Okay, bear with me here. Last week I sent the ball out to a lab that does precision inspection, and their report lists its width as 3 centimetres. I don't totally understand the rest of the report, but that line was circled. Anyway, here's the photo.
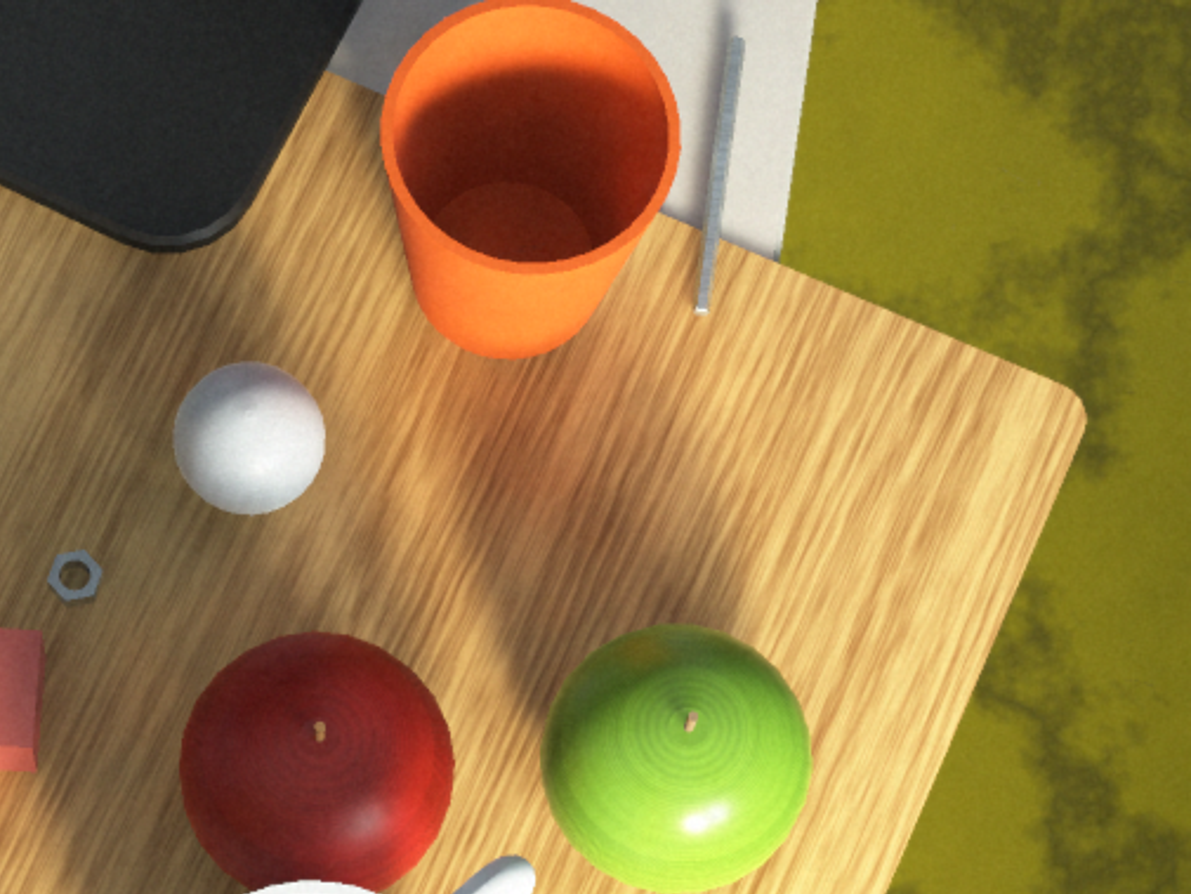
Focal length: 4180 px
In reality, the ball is 3 centimetres wide.
